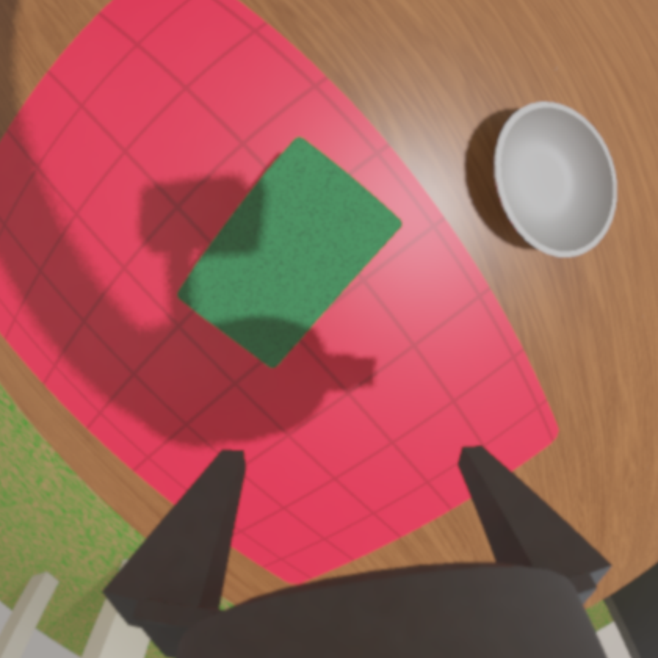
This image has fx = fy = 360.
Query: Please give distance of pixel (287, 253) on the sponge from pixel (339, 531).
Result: The 3D distance between pixel (287, 253) on the sponge and pixel (339, 531) comes to 8.7 inches.
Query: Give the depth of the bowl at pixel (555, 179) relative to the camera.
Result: The bowl at pixel (555, 179) is at a depth of 6.8 inches.
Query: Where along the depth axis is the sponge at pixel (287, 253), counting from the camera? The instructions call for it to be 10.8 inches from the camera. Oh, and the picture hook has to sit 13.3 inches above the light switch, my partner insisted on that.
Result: The range from the camera to the sponge at pixel (287, 253) is 5.9 inches.
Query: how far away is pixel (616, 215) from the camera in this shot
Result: The range from the camera to pixel (616, 215) is 7.2 inches.
